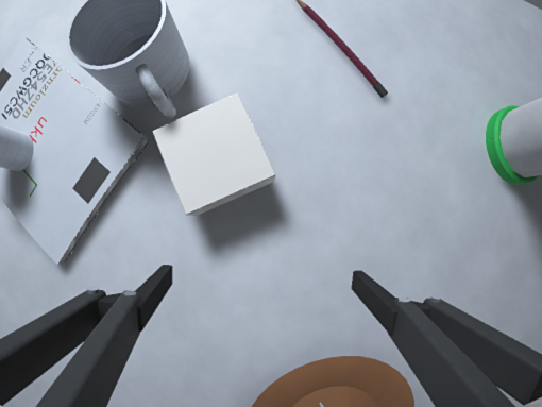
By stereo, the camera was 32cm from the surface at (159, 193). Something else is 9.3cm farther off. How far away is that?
41.3cm
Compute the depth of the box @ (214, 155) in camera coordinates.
27.1cm
